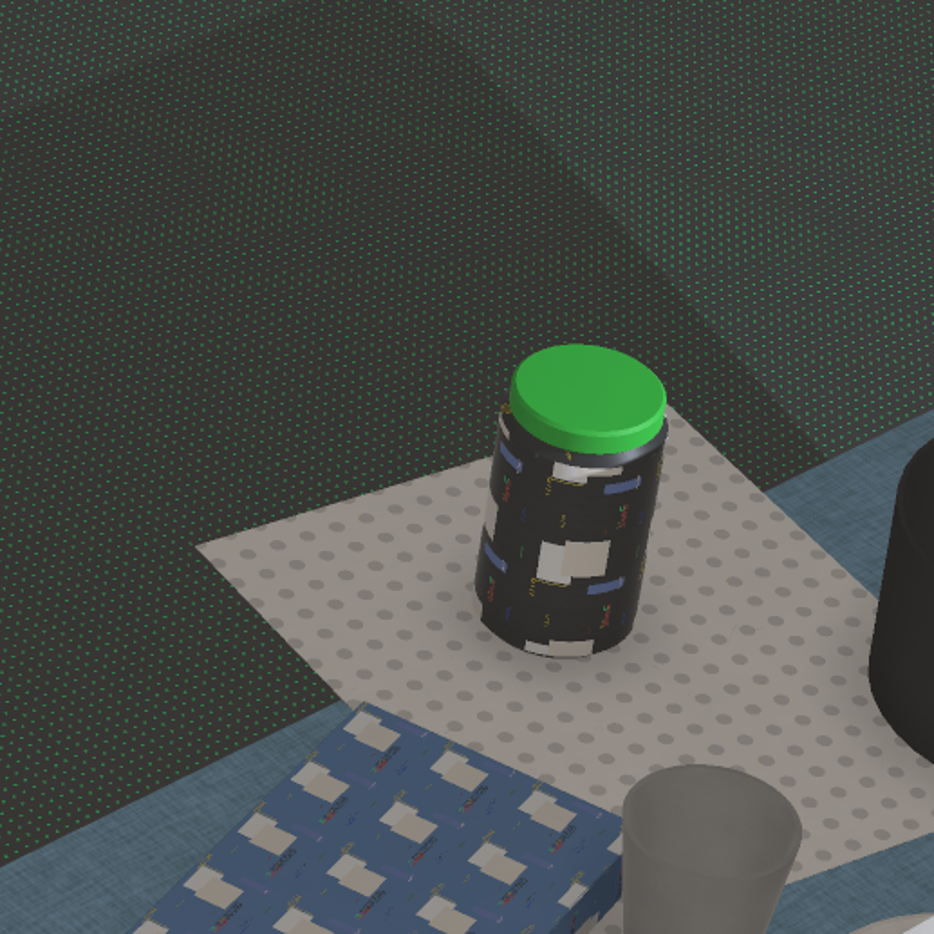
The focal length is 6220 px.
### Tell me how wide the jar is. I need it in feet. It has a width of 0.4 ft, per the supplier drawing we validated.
0.4 ft

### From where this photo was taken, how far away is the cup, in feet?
Around 13.9 ft

